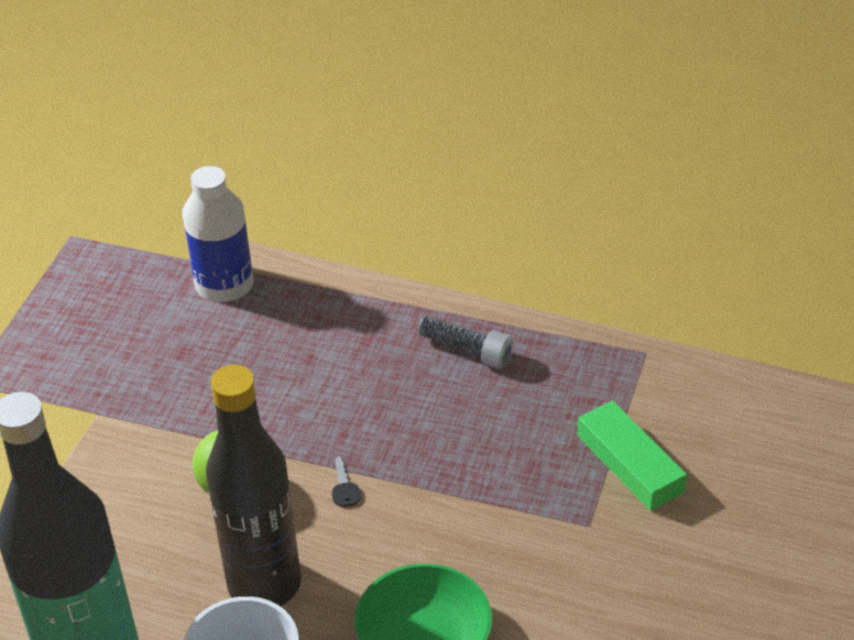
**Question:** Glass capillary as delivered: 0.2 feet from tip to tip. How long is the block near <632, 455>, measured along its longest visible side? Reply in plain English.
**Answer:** The span of the block near <632, 455> along its longest direction is 0.3 feet.

